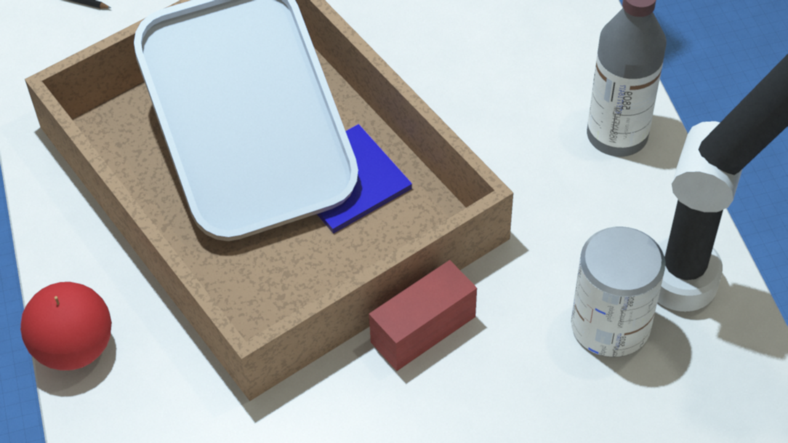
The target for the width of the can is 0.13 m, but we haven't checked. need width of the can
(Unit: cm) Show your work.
Depth ≈ 130.3 cm
Edge pixels: (576, 282), (656, 301)
Apparent span = √((656 − 576)² + (301 − 282)²) = 82 px
Focal length ≈ 1490 px
Actual span = depth × apparent span / focal length = 130.3 × 82 / 1490 = 7.2 cm
